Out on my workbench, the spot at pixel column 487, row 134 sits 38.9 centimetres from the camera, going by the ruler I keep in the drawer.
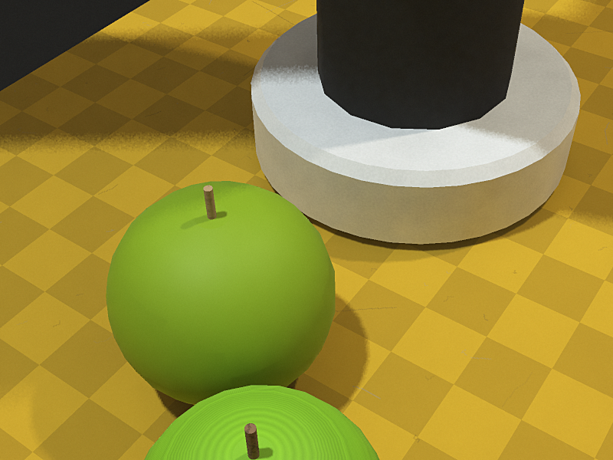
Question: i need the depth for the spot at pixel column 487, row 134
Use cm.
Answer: That's 38.9 centimetres.

